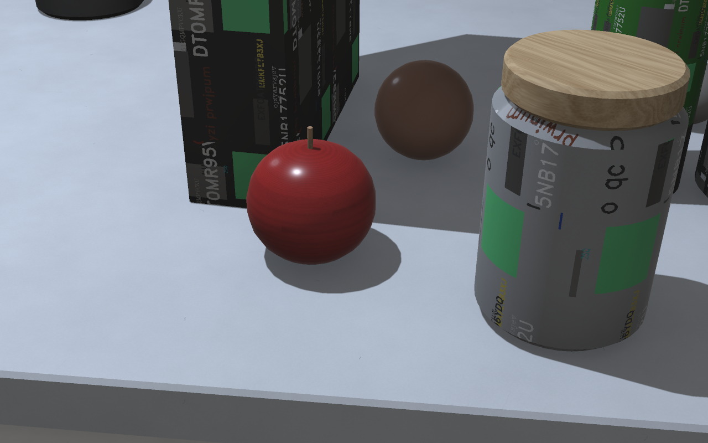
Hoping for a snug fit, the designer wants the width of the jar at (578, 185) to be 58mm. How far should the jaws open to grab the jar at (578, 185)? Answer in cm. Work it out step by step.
Distance: about 34.2 cm
Edges: (484, 181), (671, 199)
Size in pixels = sqrt((671 - 484)^2 + (199 - 181)^2) = 188 px
Focal length: about 870 px
Physical size = distance * size in pixels / focal length = 34.2 * 188 / 870 = 7.4 cm
